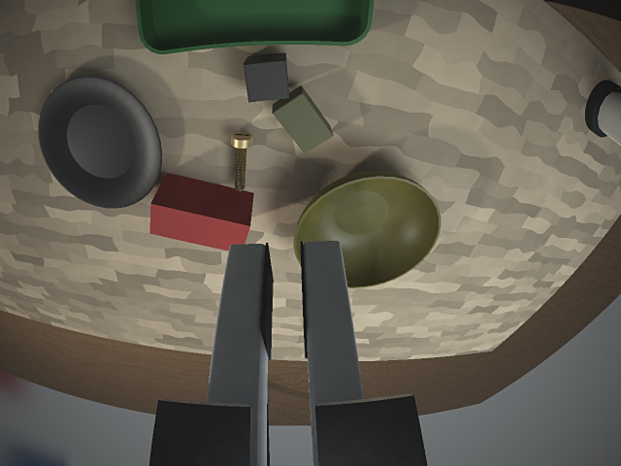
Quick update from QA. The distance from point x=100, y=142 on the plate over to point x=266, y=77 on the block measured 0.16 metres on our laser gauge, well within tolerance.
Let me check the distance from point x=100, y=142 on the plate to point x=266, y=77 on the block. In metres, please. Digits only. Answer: 0.16
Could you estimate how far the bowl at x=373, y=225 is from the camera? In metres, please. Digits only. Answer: 0.31
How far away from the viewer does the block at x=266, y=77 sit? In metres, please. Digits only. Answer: 0.18
